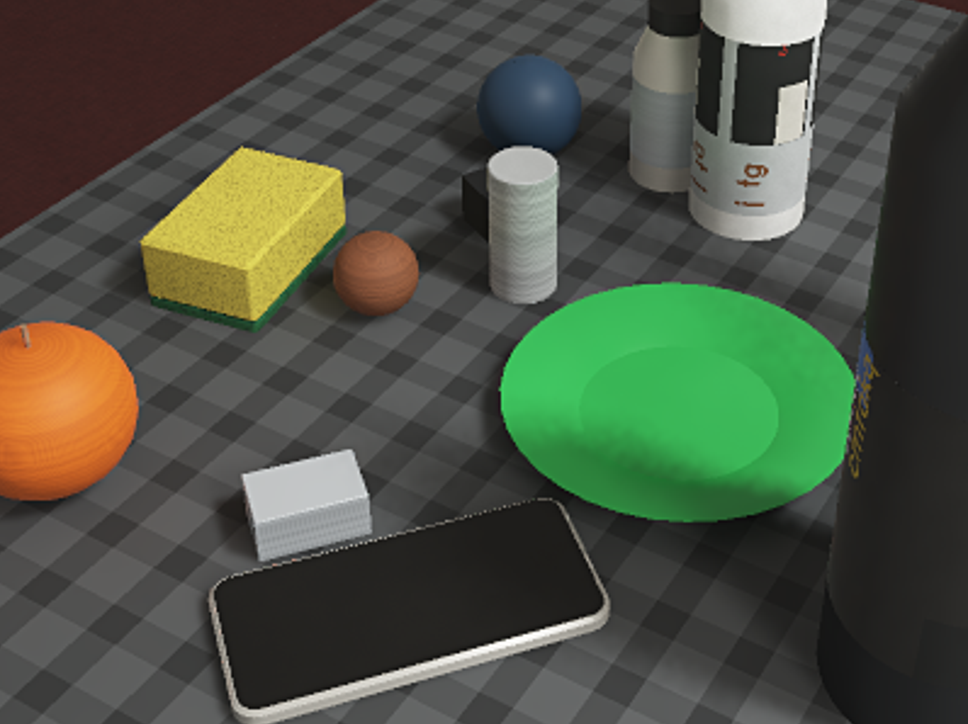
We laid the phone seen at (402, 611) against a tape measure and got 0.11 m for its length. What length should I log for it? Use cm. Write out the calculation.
Real size ~ 11.0 cm (given)
So the length is 11.0 cm.
